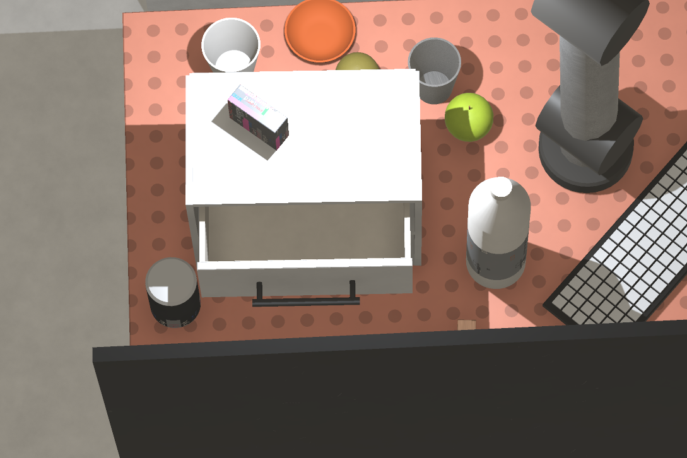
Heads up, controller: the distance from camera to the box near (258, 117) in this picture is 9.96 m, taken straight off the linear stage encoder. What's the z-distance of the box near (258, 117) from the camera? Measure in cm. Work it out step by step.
Depth = 996.0 cm (given)
No estimate is needed, so the answer is 996.0 cm.
